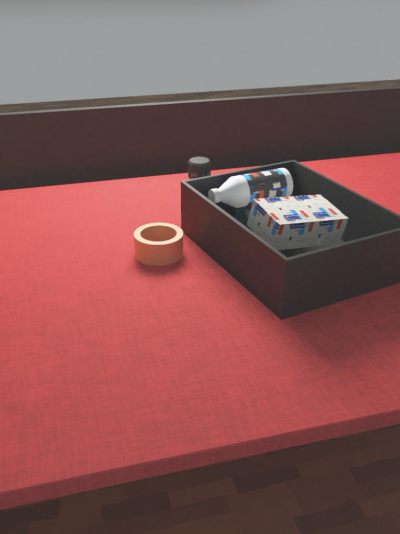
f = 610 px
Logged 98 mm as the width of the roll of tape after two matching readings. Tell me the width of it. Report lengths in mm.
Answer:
98 millimeters
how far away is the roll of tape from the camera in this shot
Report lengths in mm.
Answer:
roughly 1224 millimeters
